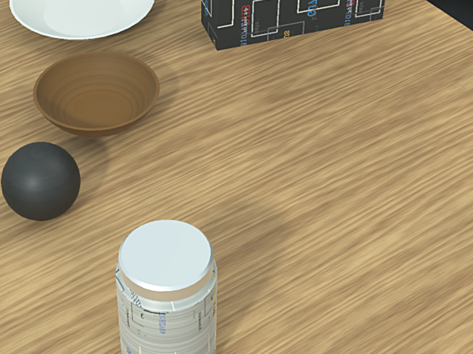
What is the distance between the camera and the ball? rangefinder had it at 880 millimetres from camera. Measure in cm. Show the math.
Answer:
Depth ≈ 88.0 cm, as given
So the depth is 88.0 cm.
